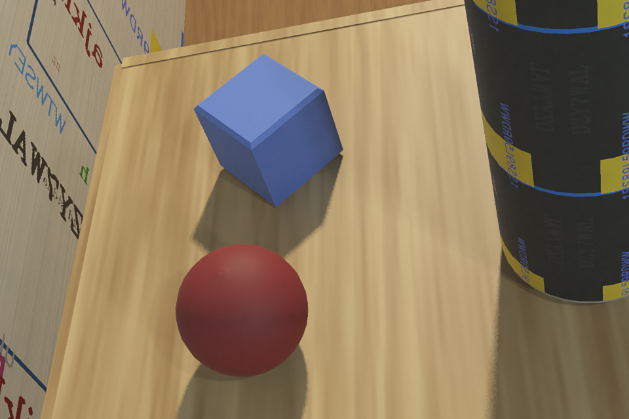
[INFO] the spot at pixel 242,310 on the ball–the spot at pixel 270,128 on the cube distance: 7.3 cm
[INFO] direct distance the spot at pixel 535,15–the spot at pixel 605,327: 11.4 cm
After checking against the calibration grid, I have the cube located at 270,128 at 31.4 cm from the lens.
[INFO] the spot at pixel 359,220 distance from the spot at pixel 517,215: 7.4 cm
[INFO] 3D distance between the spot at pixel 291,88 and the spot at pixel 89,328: 10.7 cm
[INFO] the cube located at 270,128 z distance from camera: 31.4 cm
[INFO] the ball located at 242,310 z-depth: 26.7 cm
